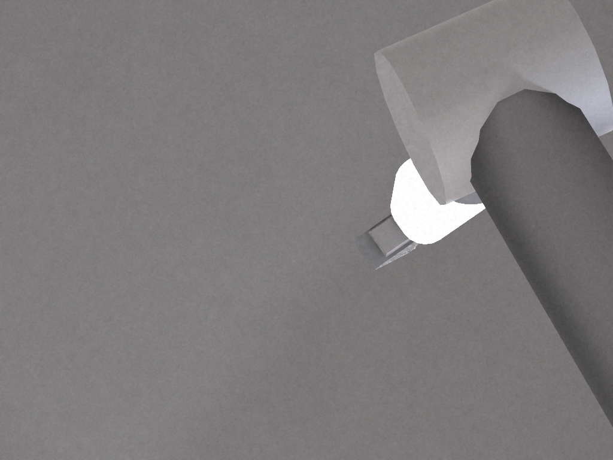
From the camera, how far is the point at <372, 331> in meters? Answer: 1.929 m
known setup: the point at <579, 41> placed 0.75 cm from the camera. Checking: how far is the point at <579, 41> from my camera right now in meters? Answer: That 0.75 cm doesn't fit this picture. I'd estimate 0.749 m.
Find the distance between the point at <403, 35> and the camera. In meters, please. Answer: 1.99 m
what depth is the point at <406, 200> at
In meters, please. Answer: 0.891 m
